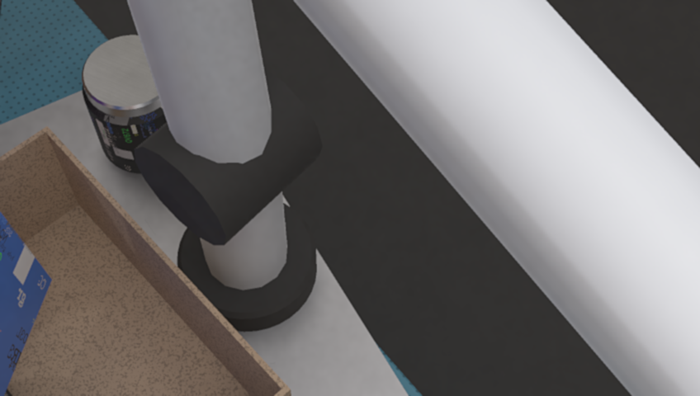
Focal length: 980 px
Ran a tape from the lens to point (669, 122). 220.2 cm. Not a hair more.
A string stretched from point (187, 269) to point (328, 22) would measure 64.9 cm.
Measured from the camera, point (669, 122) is 220.2 cm away.
